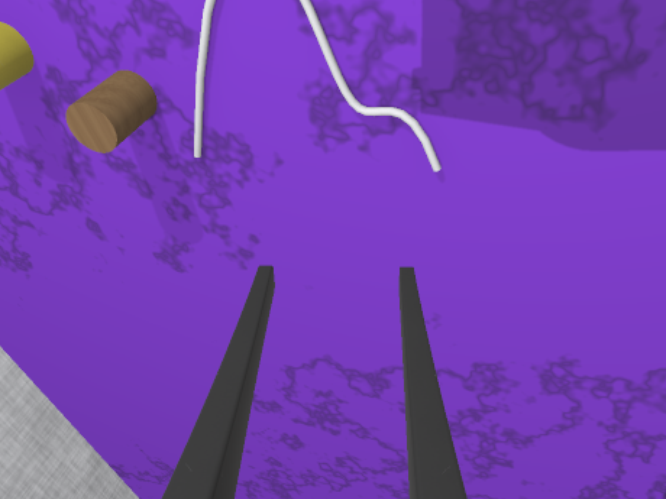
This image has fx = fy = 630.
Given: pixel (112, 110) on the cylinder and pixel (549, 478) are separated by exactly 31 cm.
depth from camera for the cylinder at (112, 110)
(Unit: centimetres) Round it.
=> 26 cm.
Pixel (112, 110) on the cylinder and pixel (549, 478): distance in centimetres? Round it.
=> 31 cm.
